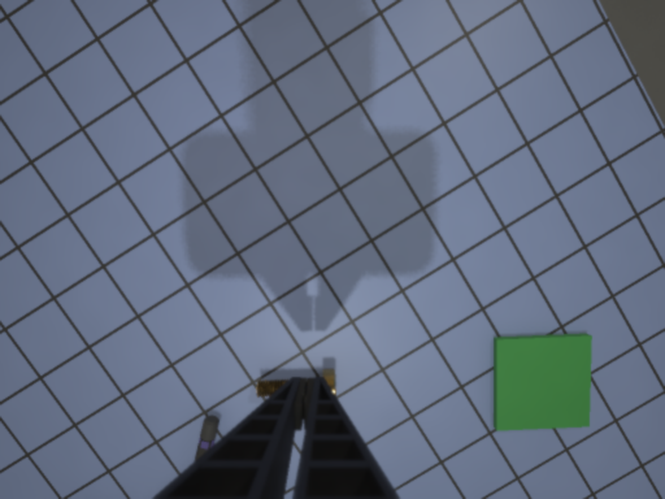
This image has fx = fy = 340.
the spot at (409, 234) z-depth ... 16.6 cm
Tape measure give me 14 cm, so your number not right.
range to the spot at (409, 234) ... 14 cm
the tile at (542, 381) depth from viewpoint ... 14.3 cm
